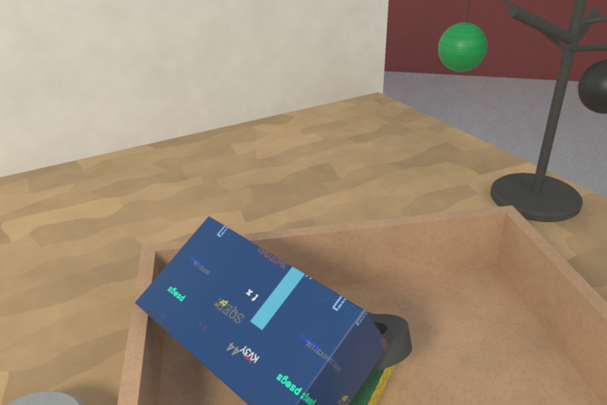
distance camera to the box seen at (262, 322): 38.8 centimetres
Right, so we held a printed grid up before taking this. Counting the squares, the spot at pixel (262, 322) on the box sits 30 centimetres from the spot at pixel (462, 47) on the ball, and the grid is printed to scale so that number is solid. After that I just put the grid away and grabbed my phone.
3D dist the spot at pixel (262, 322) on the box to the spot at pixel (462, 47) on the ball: 30 centimetres
